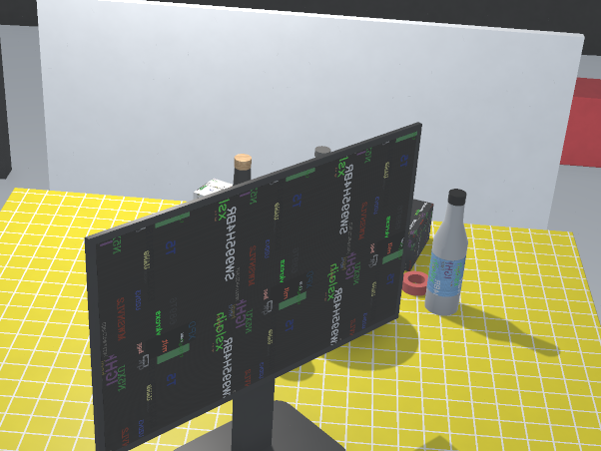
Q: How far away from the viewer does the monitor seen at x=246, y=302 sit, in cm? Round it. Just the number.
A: 141
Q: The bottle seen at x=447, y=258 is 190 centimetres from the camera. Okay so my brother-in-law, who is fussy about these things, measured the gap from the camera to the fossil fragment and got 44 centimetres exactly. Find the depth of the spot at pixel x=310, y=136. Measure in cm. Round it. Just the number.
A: 249
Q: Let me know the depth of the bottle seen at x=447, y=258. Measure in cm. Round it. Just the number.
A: 190
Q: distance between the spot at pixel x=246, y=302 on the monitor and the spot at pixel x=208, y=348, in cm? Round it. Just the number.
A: 8
